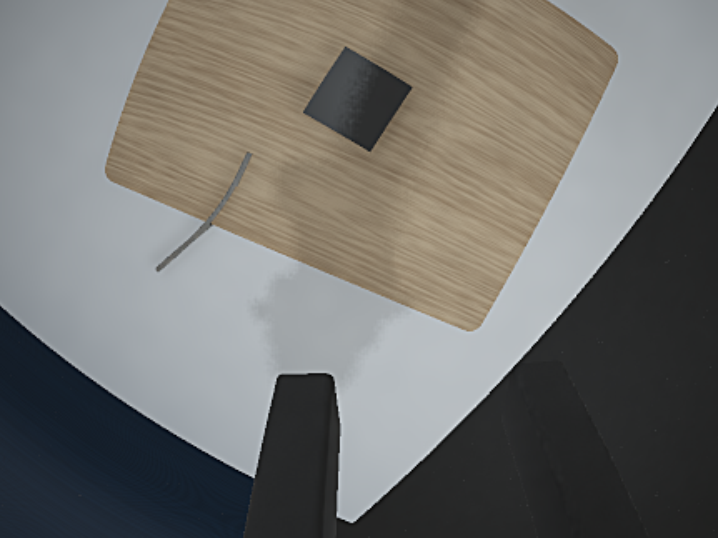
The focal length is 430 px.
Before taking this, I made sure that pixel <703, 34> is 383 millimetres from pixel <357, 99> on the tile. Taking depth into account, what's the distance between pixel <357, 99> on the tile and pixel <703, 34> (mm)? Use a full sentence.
The distance from pixel <357, 99> on the tile to pixel <703, 34> is 383 millimetres.

